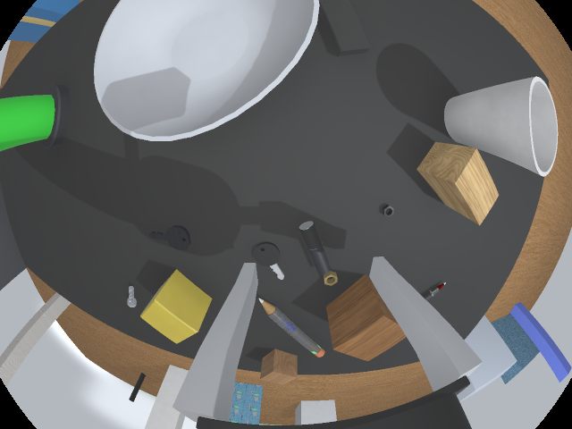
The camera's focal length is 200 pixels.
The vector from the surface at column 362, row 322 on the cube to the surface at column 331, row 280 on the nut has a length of 5.5 cm.
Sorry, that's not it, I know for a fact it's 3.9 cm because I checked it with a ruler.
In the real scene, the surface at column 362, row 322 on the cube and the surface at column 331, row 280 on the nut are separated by 3.9 cm, point to point.
